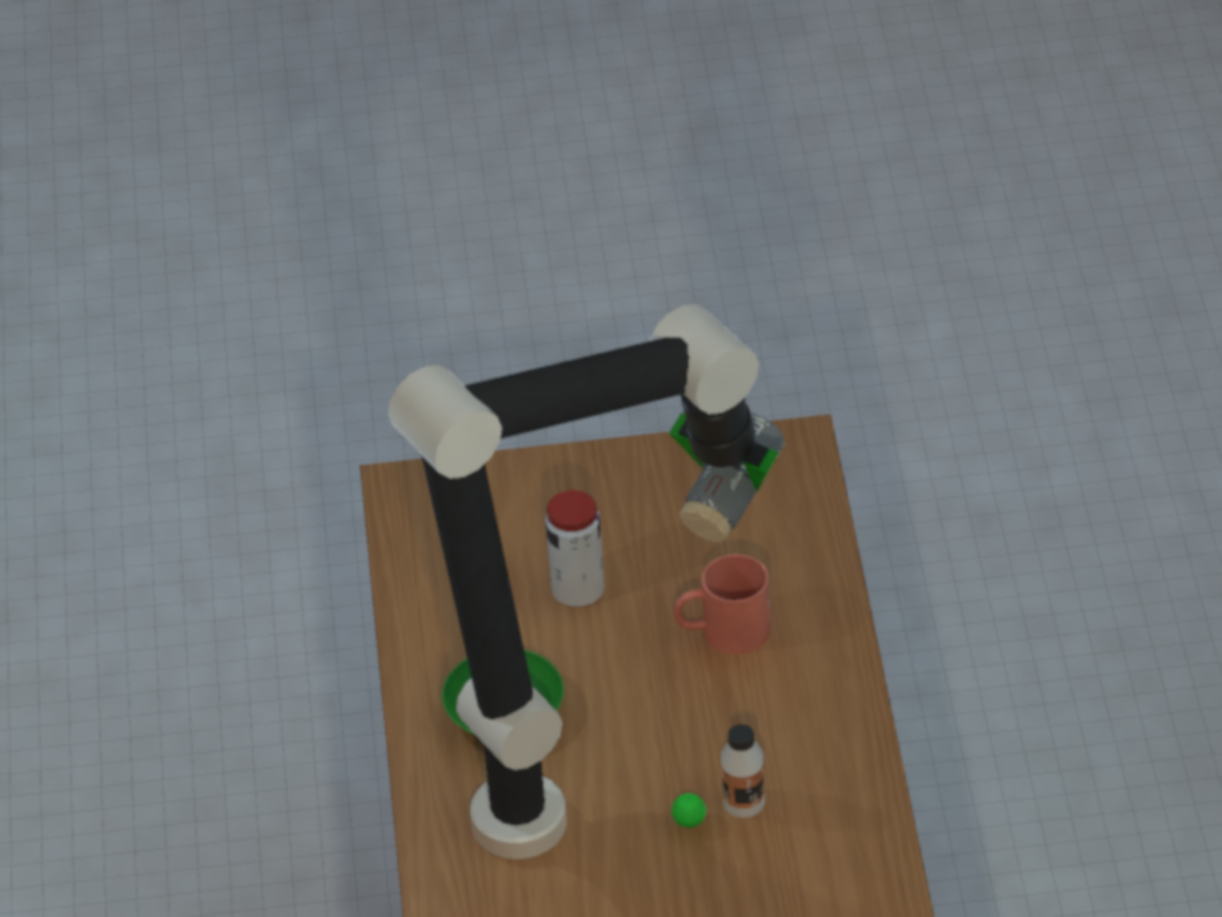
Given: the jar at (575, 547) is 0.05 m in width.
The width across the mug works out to 0.09 m.
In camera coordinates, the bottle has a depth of 4.19 m.
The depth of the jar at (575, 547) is 4.37 m.
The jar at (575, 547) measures 0.05 m across.
